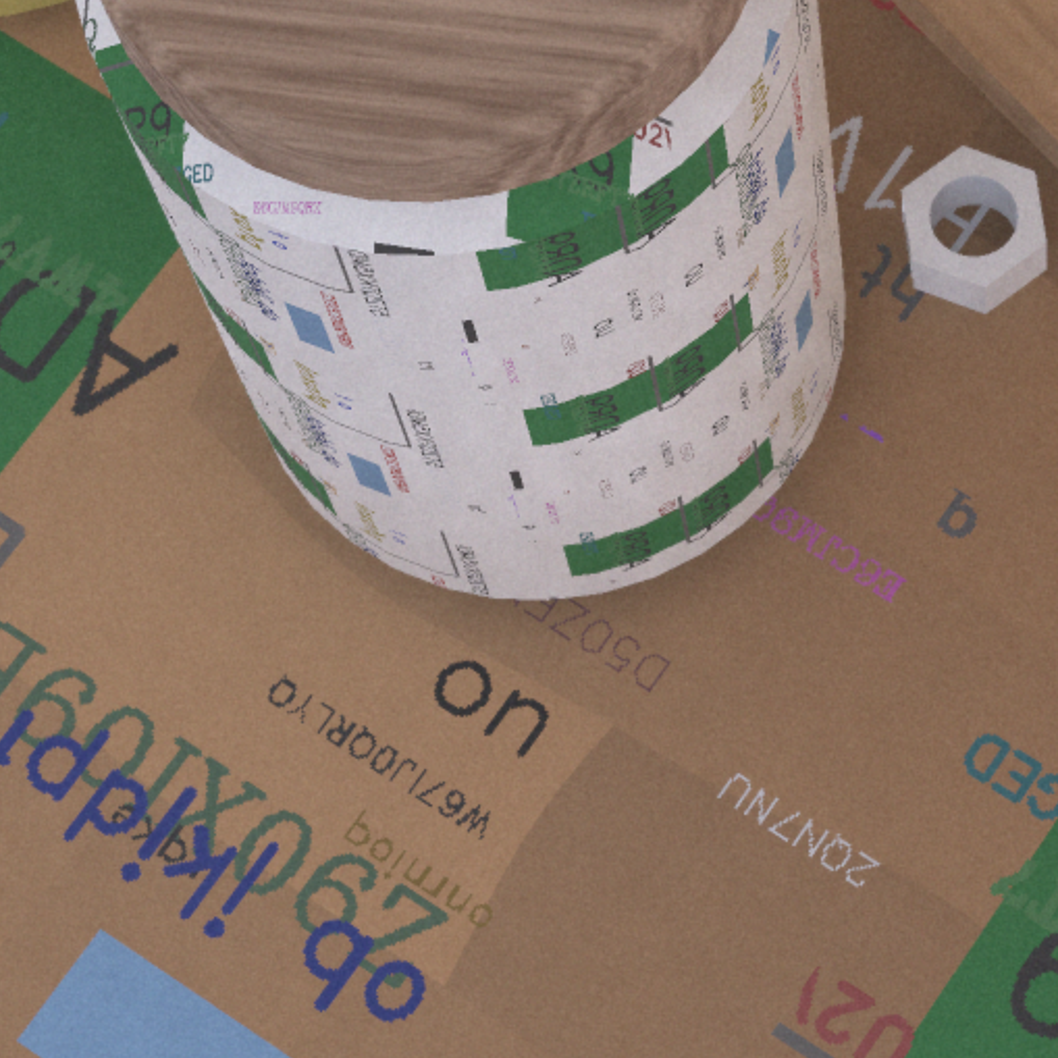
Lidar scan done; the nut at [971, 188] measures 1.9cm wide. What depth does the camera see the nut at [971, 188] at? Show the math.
True size ≈ 1.9 cm (given)
Opposite edges: (906, 240), (1041, 219)
Size in pixels = √((1041 - 906)² + (240 - 219)²) = 137 px
Focal length ≈ 4230 px
Distance from the camera = focal length × true size / size in pixels = 4230 × 1.9 / 137 = 58.7 cm
